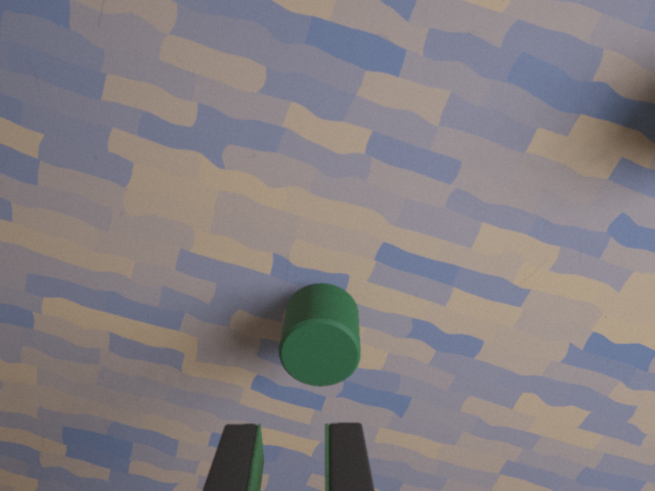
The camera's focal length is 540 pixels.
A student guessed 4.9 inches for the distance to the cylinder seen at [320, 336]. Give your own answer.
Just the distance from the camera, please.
6.4 inches
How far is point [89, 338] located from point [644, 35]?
8 inches
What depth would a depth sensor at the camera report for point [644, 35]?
5.8 inches
